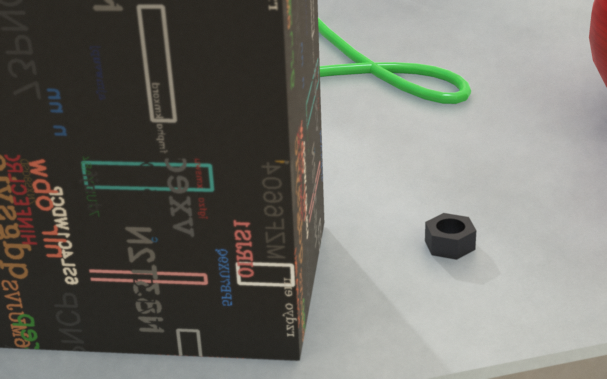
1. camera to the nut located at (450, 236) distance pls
29 centimeters
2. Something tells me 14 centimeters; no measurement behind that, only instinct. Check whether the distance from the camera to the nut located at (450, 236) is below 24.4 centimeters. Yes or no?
No
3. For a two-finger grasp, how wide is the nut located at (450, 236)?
1.4 centimeters
